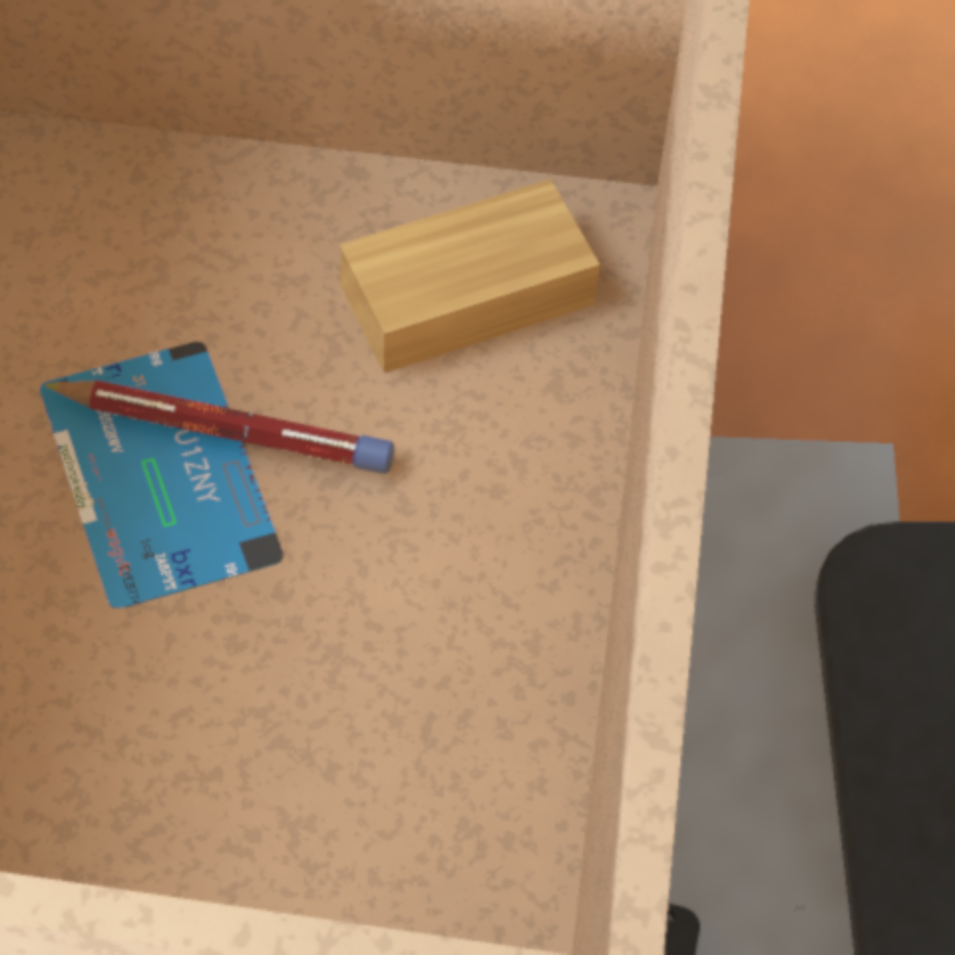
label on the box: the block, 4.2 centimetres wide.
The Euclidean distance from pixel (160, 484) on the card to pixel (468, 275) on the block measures 11.6 centimetres.
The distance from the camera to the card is 75.3 centimetres.
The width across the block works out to 4.2 centimetres.
